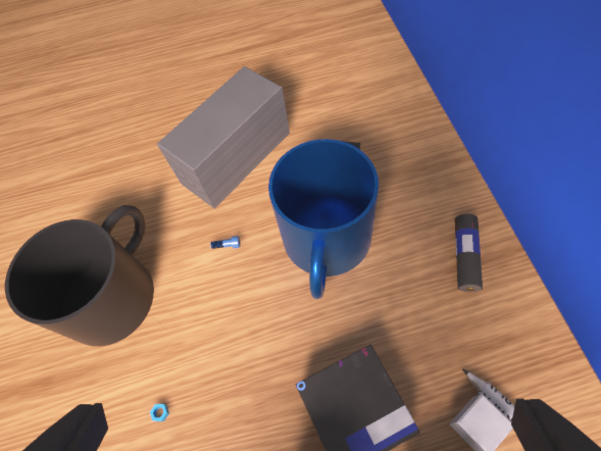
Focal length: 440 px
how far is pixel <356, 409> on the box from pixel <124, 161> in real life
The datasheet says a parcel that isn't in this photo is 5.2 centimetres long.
36.4 centimetres.

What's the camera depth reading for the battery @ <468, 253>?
39.1 centimetres.

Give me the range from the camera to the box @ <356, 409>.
32.1 centimetres.

